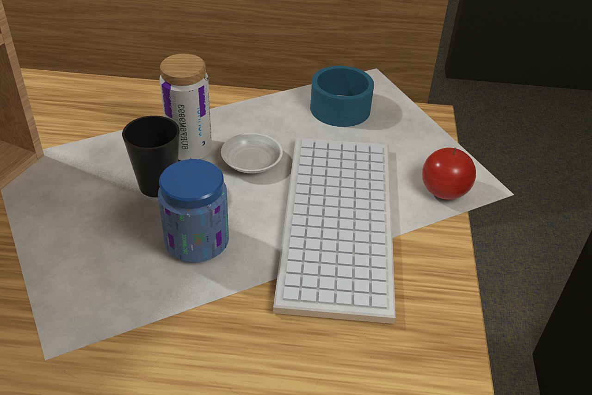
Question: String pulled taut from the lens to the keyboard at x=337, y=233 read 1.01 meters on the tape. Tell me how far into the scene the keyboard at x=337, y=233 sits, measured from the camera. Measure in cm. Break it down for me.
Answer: Depth ~ 101.0 cm, as given
Answer: 101.0 cm
